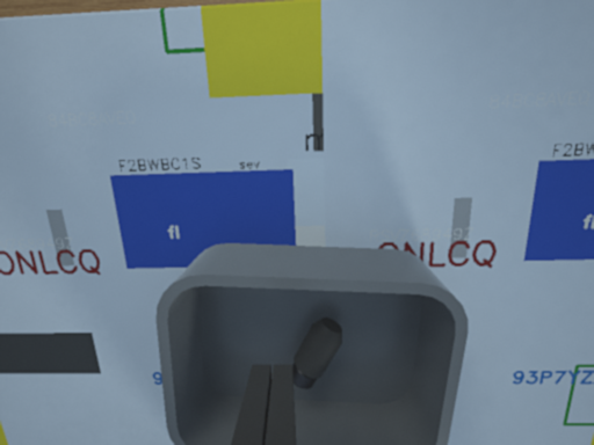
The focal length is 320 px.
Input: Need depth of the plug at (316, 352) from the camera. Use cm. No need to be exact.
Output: 20
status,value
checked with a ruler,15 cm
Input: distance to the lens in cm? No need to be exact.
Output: 15
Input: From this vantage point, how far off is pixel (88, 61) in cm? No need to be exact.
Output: 14
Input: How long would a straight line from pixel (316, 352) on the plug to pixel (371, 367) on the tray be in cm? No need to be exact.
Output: 4
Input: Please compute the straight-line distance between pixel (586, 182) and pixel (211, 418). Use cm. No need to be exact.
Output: 21
